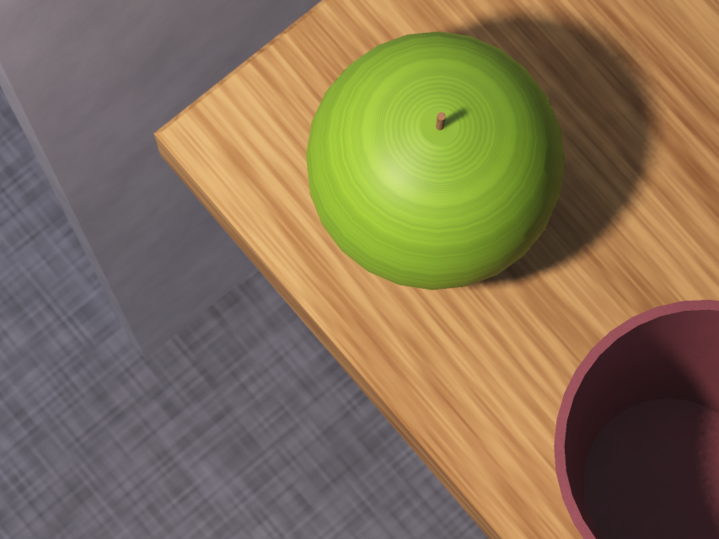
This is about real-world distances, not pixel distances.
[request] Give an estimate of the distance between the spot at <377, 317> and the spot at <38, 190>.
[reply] 35.2 inches
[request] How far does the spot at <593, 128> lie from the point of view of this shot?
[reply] 28.1 inches
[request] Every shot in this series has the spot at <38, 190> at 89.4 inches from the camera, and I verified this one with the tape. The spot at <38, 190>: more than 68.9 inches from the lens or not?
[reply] Yes
